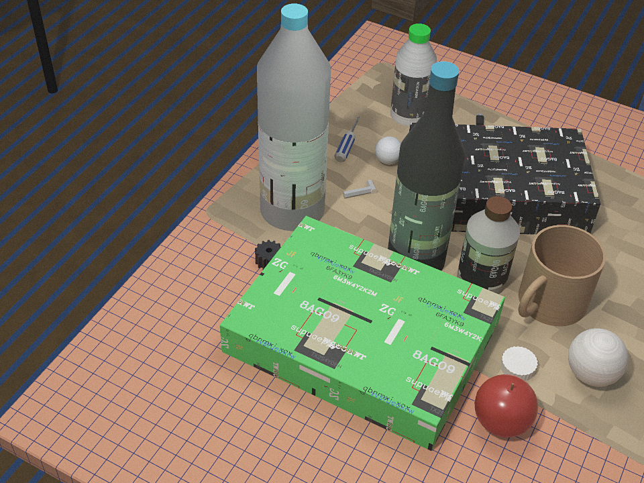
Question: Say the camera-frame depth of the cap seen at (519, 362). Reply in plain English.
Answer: Around 109.2 centimeters.

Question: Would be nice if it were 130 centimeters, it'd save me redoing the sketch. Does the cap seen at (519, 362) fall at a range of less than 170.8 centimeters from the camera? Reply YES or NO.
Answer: YES

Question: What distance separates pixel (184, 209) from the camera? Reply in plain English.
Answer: Looks like 234.4 centimeters.

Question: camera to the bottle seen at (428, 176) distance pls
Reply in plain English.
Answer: It's roughly 106 centimeters from the lens.

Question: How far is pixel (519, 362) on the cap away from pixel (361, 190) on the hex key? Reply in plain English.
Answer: Straight line: 33.9 centimeters.

